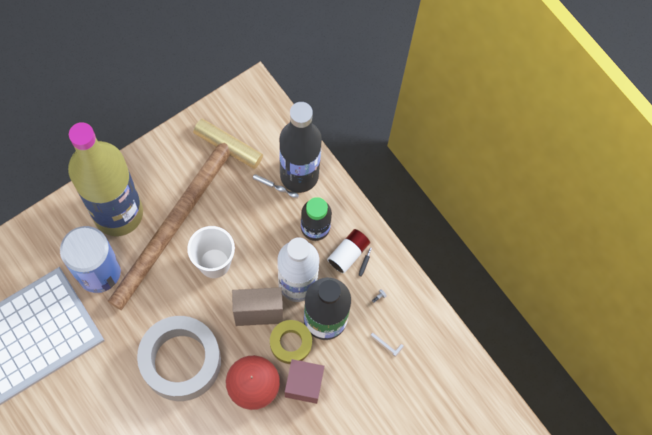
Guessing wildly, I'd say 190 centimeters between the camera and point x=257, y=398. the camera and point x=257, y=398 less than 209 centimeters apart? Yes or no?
Yes
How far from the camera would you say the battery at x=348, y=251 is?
Approximately 157 centimeters
